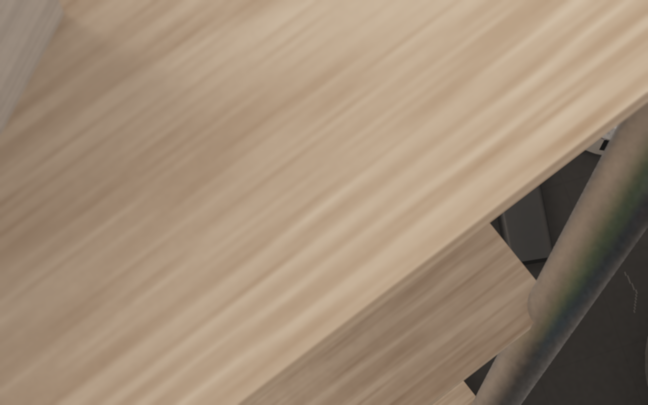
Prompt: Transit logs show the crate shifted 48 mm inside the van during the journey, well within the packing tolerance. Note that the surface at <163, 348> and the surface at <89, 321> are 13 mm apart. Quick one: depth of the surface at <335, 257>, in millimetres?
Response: 337 mm

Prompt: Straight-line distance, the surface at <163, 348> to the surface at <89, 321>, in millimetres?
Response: 13 mm

